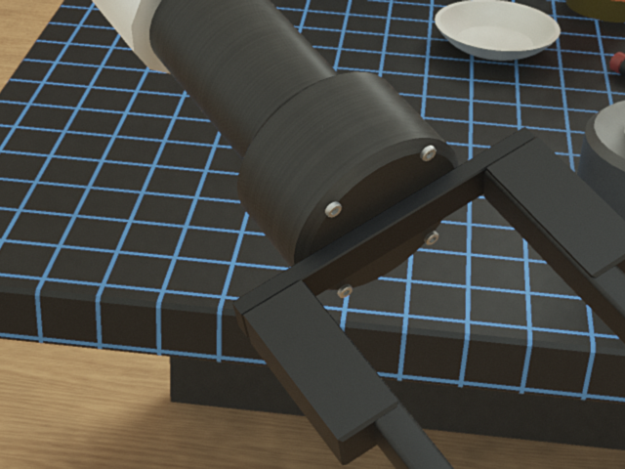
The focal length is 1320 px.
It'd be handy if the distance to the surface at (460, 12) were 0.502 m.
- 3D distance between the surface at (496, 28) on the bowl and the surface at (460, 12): 0.025 m
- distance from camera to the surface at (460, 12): 0.84 m
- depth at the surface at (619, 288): 0.377 m
